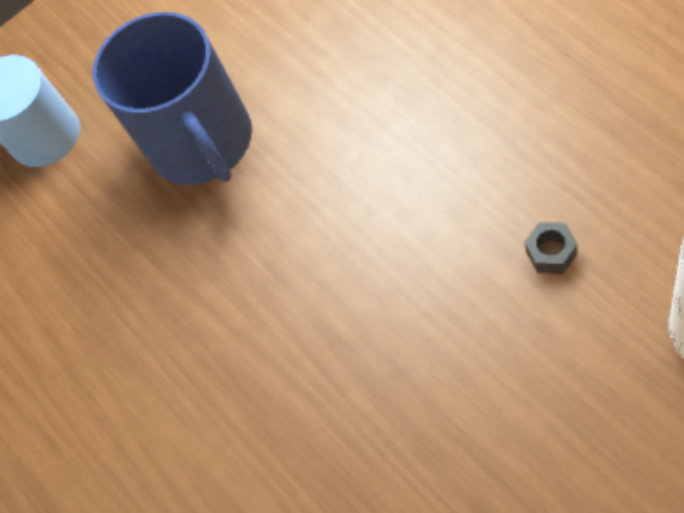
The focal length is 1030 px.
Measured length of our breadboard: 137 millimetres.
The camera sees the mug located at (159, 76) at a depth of 829 millimetres.
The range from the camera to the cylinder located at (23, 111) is 806 millimetres.
